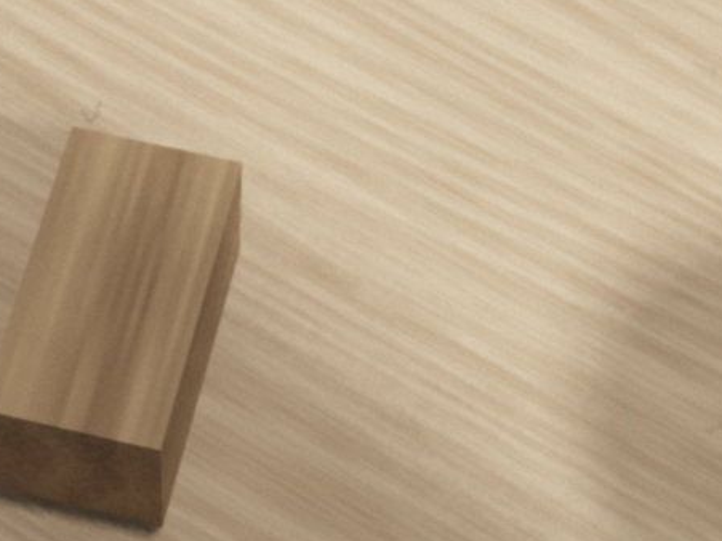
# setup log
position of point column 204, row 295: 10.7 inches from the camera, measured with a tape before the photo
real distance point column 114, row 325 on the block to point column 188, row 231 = 0.6 inches
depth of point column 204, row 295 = 10.7 inches
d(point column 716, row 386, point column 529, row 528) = 1.2 inches
